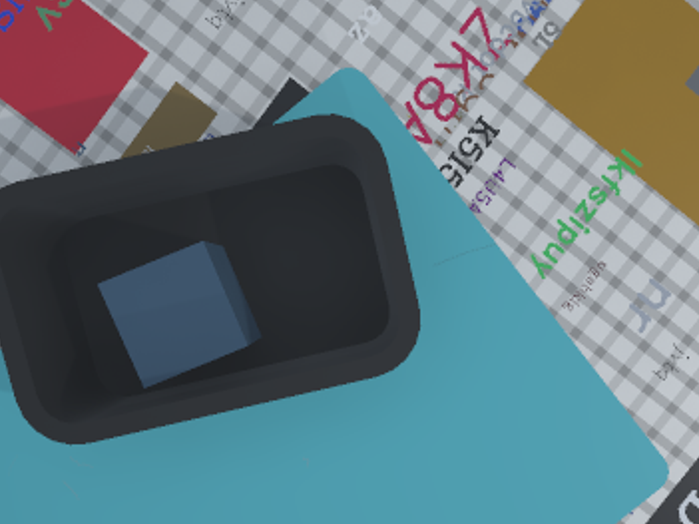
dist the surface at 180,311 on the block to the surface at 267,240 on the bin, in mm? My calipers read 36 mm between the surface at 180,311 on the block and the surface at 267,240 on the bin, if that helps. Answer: 36 mm
